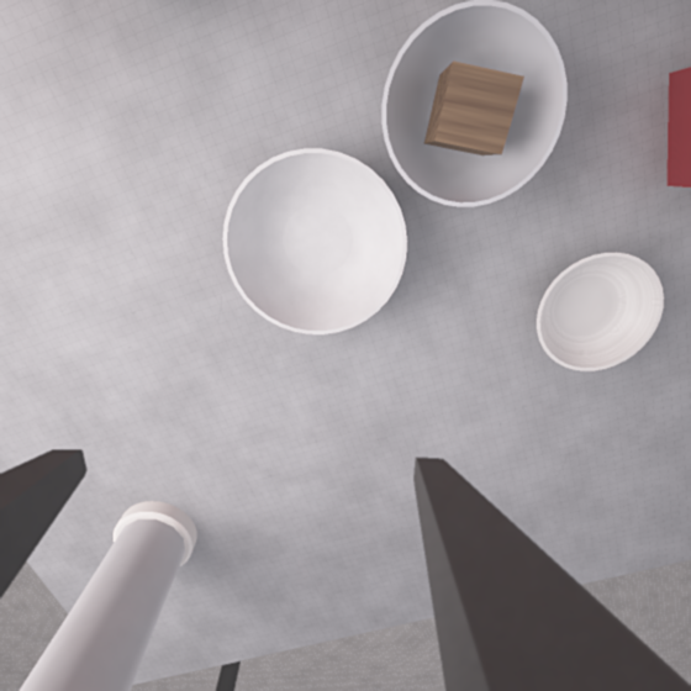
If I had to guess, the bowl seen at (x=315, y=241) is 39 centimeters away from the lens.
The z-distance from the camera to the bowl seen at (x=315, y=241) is 40.4 centimeters.
